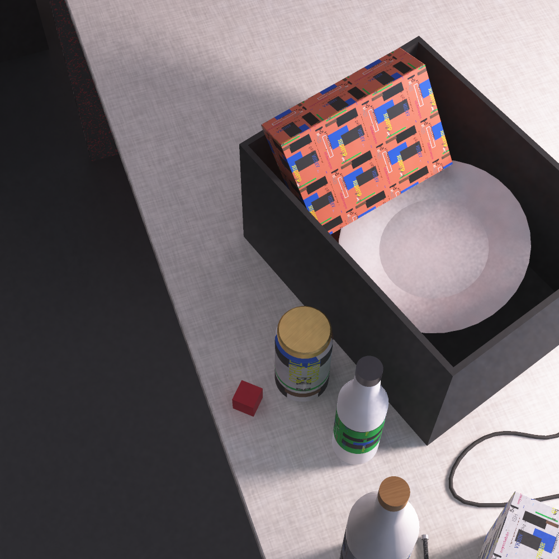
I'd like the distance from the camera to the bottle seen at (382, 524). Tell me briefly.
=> Somewhere near 40.8 in.
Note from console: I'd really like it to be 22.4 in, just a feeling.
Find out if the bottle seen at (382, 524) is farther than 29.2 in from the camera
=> Yep
